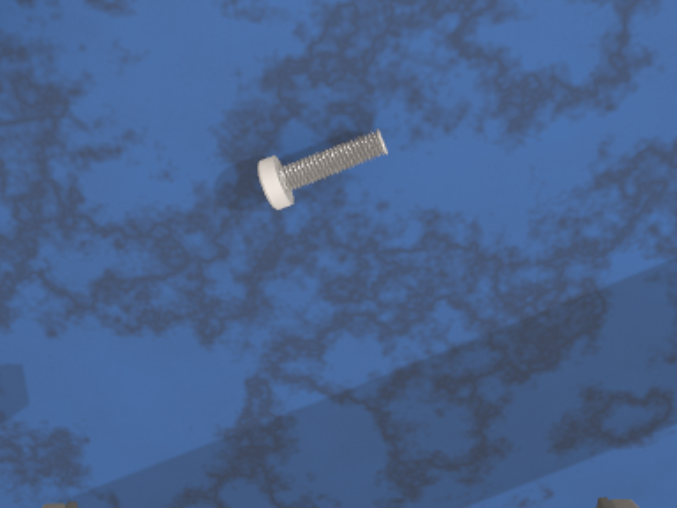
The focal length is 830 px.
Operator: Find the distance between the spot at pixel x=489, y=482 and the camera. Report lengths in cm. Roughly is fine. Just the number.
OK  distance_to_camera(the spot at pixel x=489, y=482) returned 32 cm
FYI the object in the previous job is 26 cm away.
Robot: 32
